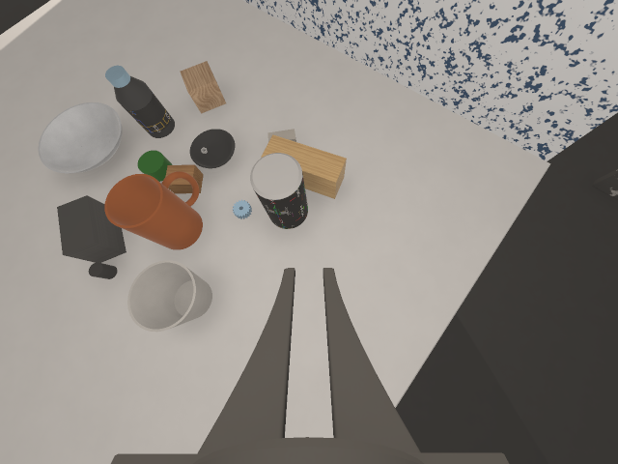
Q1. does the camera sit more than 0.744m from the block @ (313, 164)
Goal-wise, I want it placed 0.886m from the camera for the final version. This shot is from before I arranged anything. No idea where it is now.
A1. no

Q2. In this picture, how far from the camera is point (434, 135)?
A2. around 0.465m

